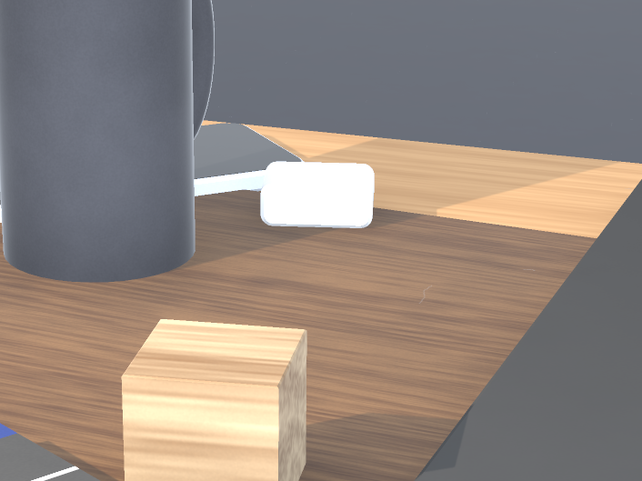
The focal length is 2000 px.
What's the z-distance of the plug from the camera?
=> 71.8 cm
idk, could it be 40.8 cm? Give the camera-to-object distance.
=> 71.8 cm
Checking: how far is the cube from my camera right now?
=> 49.5 cm
